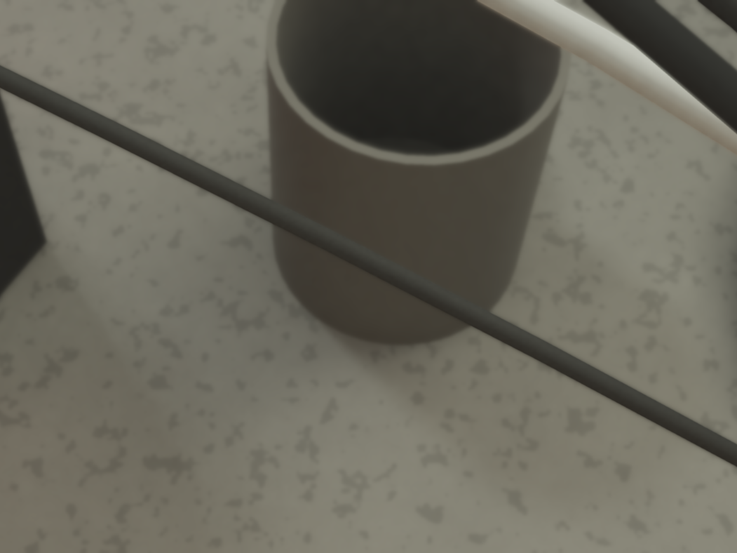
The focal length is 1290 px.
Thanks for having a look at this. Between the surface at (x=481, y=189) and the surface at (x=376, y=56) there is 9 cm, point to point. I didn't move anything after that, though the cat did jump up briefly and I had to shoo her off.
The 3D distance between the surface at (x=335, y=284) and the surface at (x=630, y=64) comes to 24 cm.
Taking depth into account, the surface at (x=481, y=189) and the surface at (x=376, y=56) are 9 cm apart.
